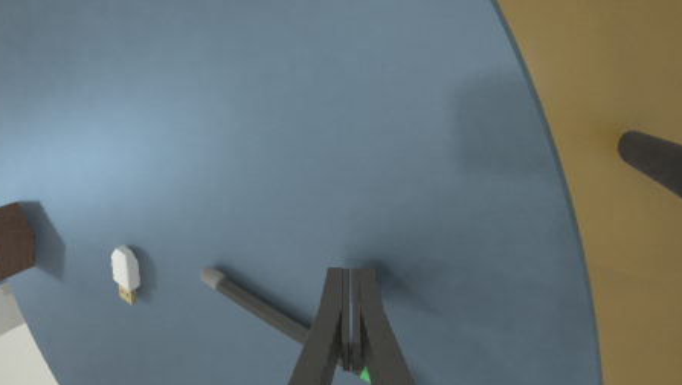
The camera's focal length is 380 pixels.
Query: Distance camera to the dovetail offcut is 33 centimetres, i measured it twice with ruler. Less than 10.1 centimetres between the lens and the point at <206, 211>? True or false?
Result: False.
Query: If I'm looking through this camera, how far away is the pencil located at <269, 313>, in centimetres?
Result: 14.4 centimetres.
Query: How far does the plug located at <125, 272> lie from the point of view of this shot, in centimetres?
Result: 18 centimetres.
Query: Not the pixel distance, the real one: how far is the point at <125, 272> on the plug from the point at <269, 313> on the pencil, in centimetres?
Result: 9.5 centimetres.
